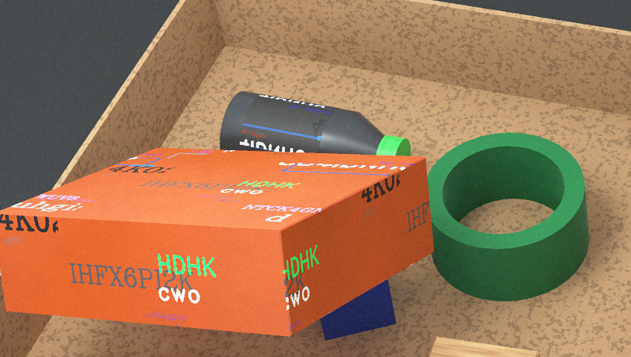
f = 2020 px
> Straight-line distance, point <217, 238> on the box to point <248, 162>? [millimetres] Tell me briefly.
Roughly 149mm.
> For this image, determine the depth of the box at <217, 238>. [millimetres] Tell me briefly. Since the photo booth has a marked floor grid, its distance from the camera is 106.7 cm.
Using the given value, 1067mm.
